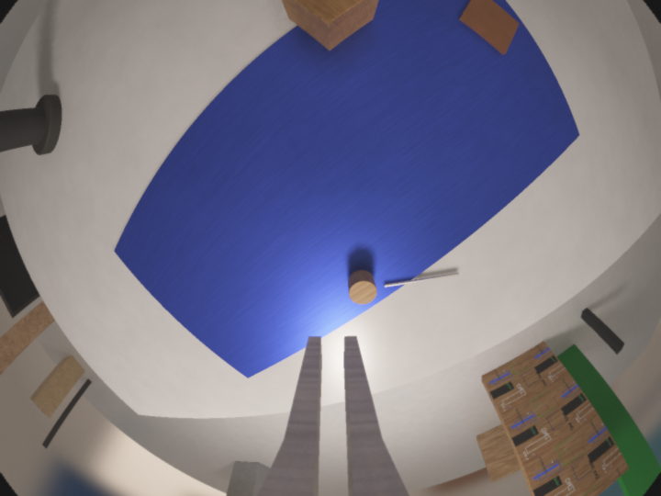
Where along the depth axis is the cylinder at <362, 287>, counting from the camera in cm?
21.3 cm.
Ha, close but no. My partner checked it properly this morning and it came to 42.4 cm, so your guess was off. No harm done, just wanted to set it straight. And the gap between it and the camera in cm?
42.4 cm.
